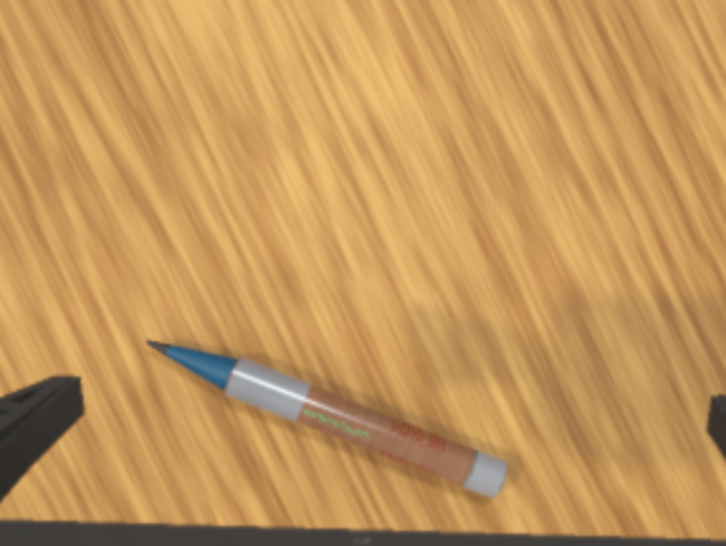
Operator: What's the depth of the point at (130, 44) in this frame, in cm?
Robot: ~24.7 cm
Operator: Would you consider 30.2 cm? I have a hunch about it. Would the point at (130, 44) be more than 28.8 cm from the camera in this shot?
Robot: no
